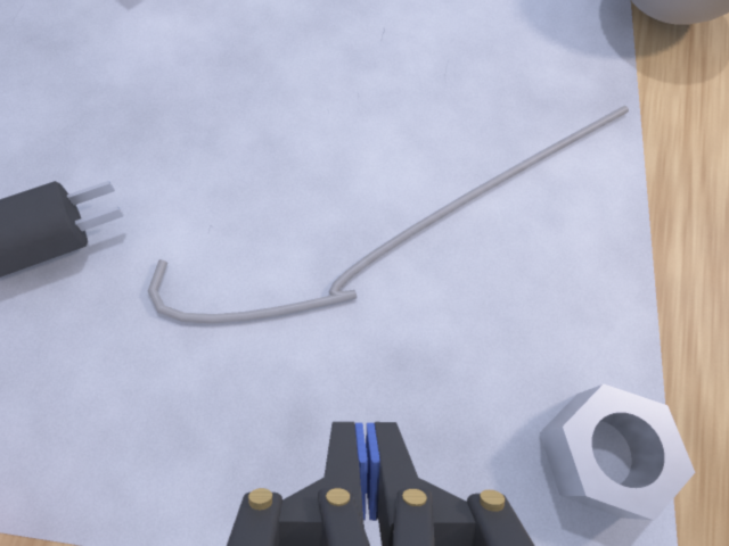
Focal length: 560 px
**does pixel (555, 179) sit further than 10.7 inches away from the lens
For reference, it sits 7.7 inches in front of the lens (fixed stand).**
no

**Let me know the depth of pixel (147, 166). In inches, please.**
7.2

